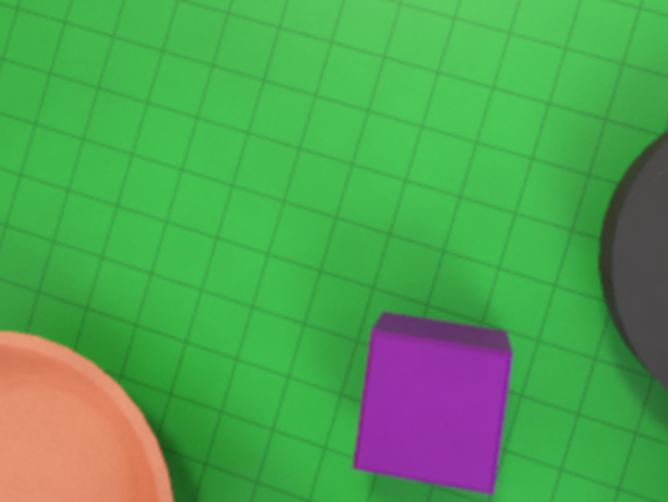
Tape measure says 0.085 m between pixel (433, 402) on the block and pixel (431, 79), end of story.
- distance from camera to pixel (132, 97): 0.246 m
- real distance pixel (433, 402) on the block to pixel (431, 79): 0.085 m
